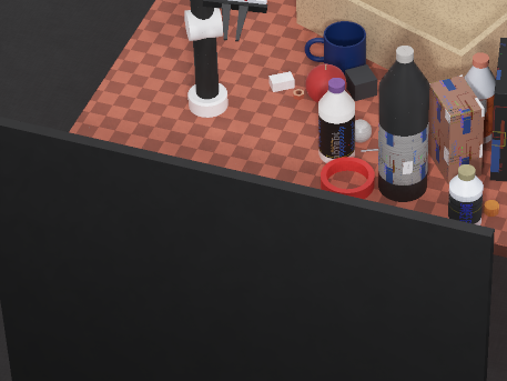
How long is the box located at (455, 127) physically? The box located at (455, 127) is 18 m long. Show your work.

18 m can't be right, so I'll go by the picture.
Depth ~ 406.8 cm
Edges: (454, 176), (457, 77)
Span in pixels = sqrt((457 - 454)**2 + (176 - 77)**2) = 99 px
Focal length ~ 2270 px
Actual span = depth * span in pixels / focal length = 406.8 * 99 / 2270 = 17.7 cm
